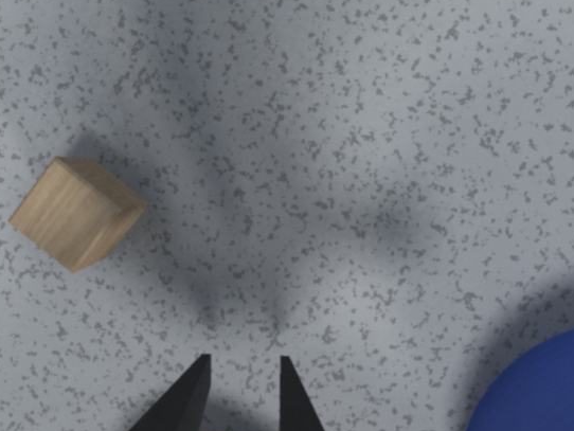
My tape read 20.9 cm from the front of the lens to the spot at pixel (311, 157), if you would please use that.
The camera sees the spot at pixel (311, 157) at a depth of 20.9 cm.
